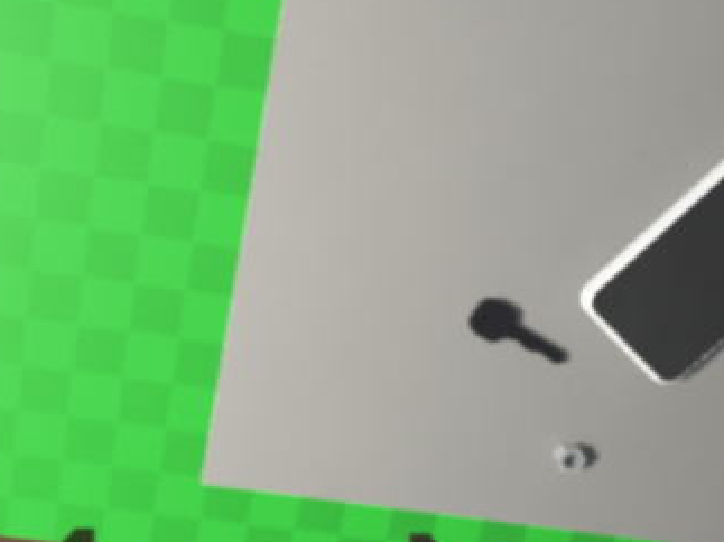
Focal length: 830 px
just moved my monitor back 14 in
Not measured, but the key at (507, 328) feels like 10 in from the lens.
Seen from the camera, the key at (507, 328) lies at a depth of 17 in.
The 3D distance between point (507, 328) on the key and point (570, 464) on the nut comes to 3 in.
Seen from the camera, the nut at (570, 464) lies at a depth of 18 in.
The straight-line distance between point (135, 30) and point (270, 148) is 3 in.
